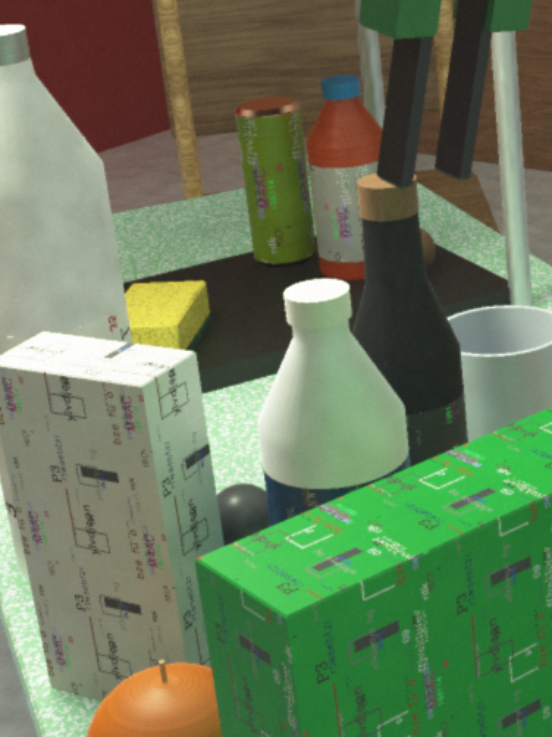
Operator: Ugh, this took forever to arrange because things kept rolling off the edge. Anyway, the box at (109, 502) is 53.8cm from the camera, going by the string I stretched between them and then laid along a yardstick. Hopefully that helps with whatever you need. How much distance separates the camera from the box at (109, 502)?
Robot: 53.8cm.
